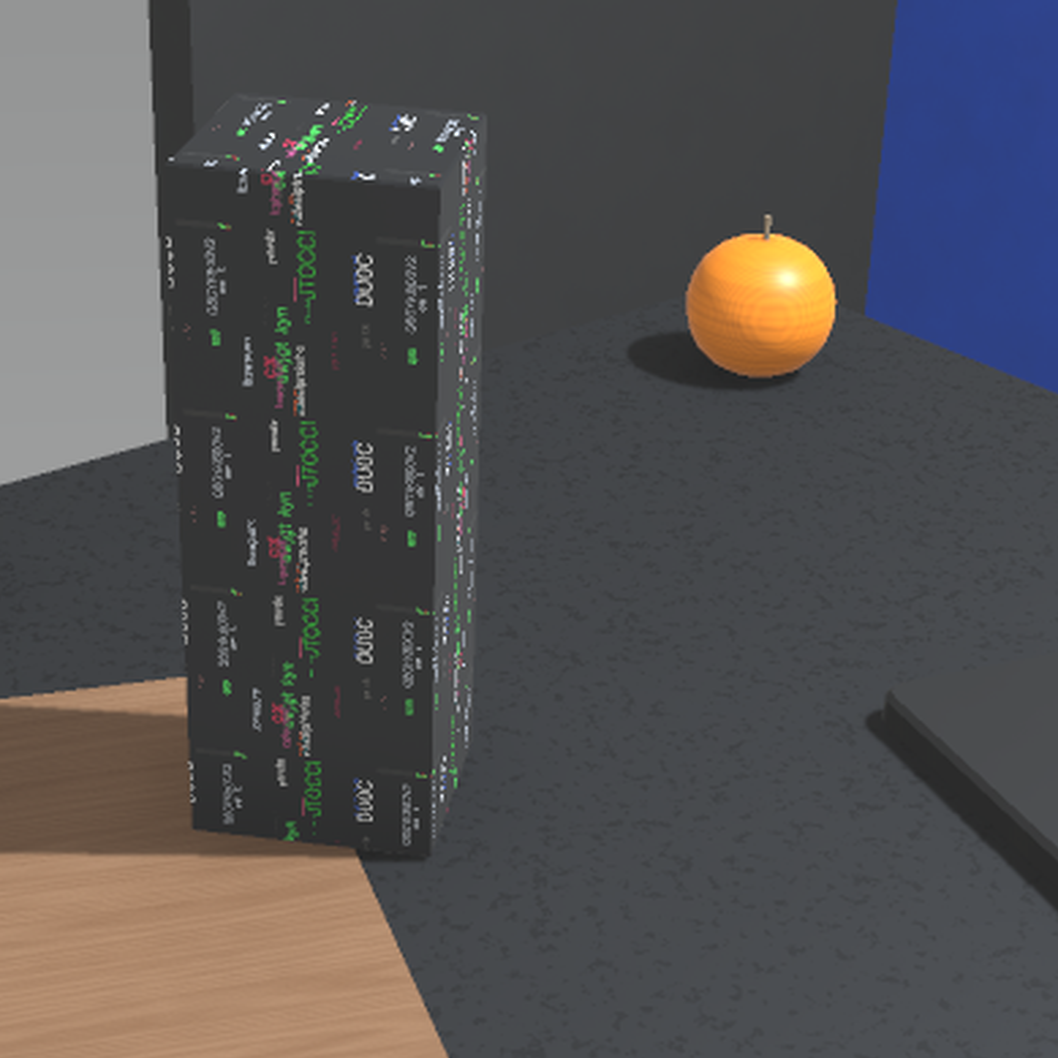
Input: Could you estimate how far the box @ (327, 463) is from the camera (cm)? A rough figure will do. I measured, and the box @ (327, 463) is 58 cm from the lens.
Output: According to the information above, 58 cm.
